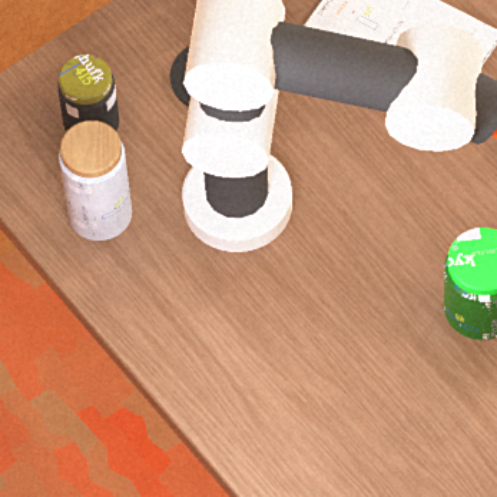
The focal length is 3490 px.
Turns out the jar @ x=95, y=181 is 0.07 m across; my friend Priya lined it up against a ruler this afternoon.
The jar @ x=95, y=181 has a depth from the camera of 3.87 m.
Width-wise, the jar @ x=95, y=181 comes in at 0.07 m.
